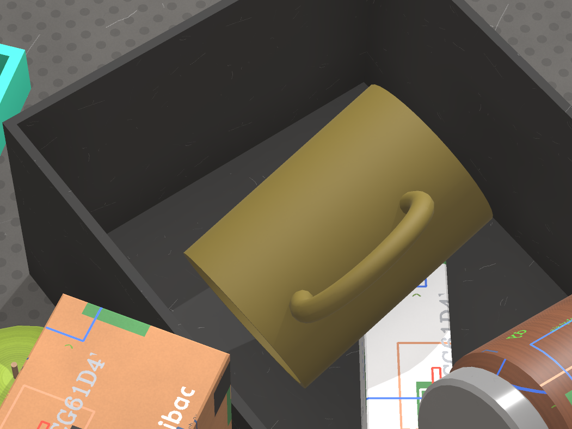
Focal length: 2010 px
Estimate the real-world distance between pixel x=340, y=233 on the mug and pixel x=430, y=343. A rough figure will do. 0.07 m.
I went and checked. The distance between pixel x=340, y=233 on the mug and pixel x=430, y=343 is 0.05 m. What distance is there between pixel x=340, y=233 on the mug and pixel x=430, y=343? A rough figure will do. 0.05 m.
